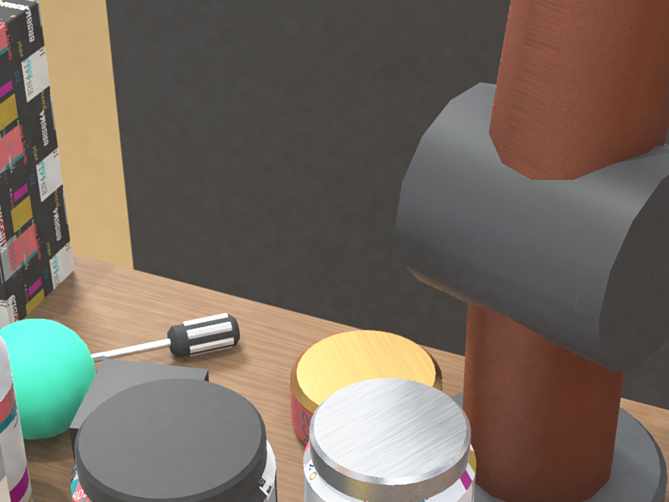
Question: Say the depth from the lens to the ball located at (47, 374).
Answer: 776 millimetres

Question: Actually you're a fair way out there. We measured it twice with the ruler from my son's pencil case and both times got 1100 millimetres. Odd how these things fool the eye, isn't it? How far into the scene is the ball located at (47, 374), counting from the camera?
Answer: 1100 millimetres

